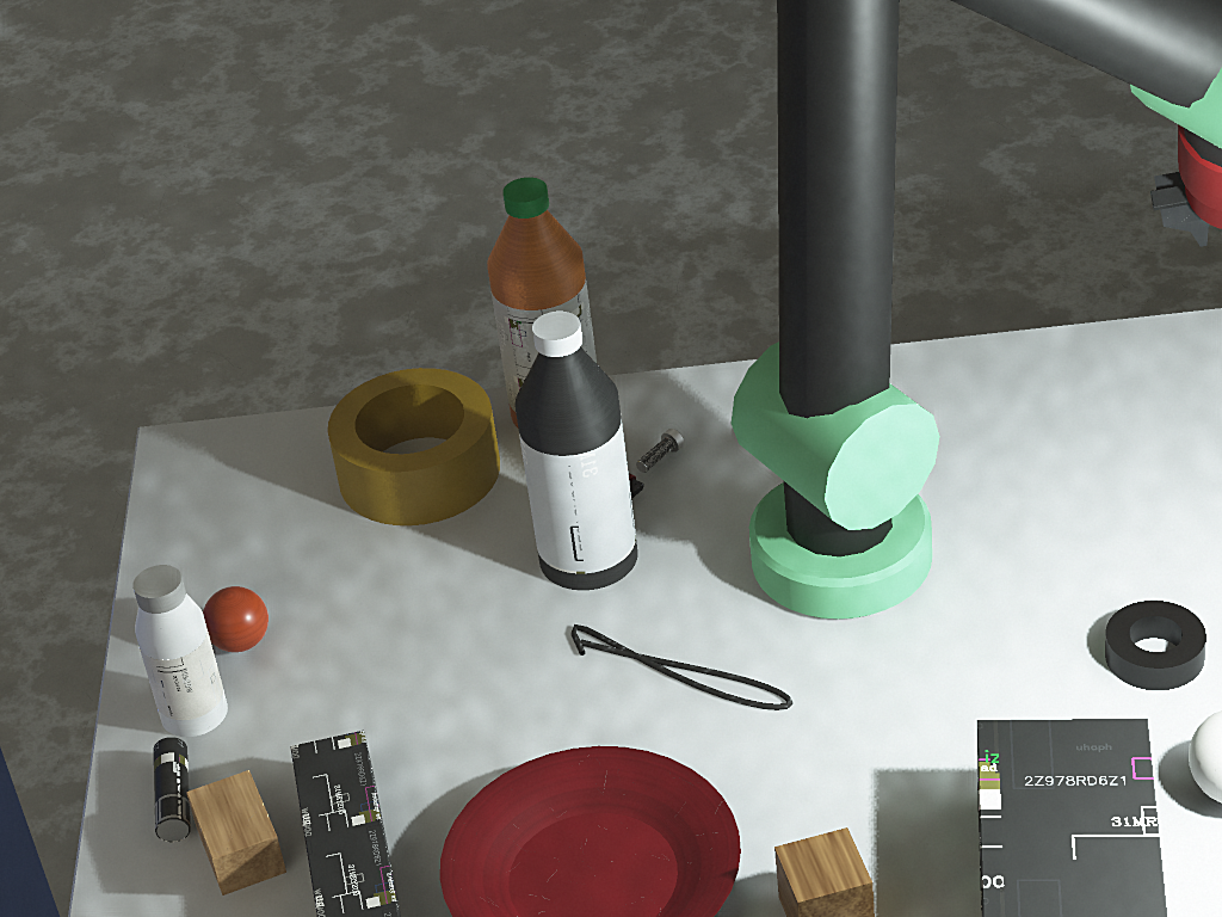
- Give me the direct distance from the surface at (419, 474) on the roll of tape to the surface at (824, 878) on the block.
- 0.45 m.
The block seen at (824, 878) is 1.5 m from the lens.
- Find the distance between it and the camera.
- 1.5 m.
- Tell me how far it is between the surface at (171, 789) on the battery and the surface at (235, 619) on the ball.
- 0.14 m.
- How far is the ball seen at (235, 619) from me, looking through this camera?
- 1.73 m.
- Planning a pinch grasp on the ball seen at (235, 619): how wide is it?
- 0.04 m.
